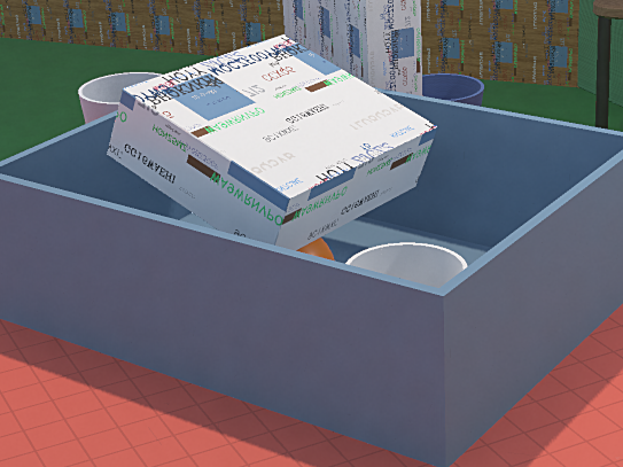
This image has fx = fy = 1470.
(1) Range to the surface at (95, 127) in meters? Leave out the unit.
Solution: 1.166
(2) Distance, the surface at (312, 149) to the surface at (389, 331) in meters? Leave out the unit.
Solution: 0.199
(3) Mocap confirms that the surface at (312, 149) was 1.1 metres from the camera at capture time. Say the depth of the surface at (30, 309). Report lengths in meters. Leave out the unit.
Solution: 1.154
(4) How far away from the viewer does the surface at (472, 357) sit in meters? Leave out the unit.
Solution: 0.954
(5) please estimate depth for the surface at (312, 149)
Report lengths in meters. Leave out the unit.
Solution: 1.1
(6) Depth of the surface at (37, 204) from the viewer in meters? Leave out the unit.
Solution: 1.102
